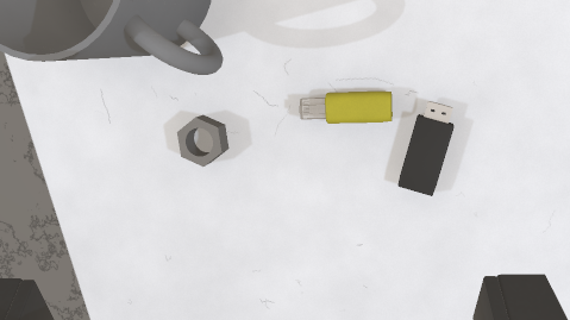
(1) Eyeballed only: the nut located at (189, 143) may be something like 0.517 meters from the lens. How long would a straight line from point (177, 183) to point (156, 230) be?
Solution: Roughly 0.035 meters.
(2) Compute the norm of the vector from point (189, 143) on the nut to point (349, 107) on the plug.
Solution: Roughly 0.1 meters.
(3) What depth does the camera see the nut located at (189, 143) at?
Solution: Roughly 0.382 meters.
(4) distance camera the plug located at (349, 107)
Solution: Roughly 0.351 meters.
